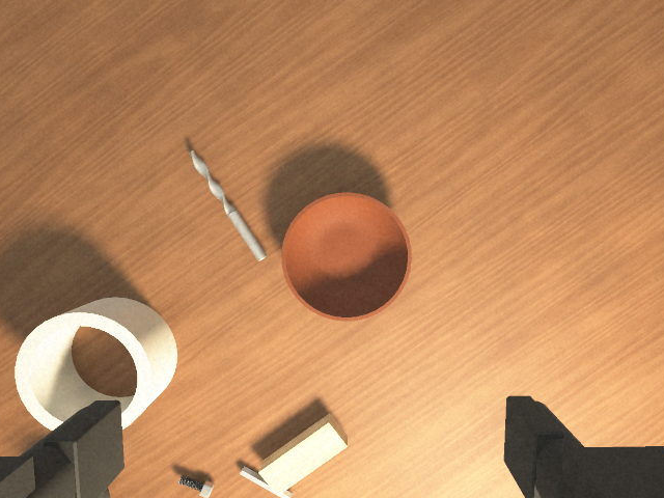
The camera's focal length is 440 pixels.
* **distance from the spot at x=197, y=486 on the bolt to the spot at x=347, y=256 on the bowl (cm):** 23
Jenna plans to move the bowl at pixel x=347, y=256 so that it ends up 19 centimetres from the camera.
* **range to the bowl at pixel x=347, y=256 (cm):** 36
